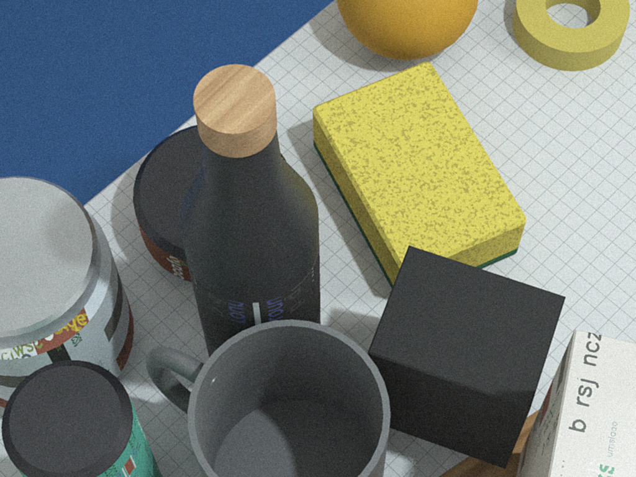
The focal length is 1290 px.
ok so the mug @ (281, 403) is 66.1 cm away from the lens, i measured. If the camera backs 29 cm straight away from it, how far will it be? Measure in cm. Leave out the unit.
95.1

